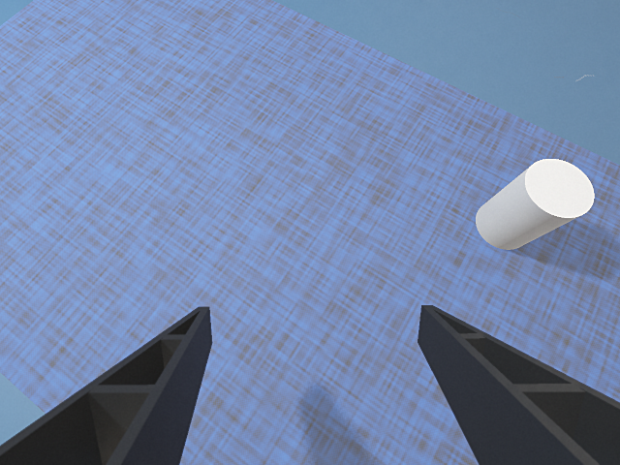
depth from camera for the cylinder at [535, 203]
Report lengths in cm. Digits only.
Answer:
16.4
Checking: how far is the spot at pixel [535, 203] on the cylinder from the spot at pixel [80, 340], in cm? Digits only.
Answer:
22.1
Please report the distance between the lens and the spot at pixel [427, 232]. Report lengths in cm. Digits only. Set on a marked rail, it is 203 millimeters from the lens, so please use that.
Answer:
20.3
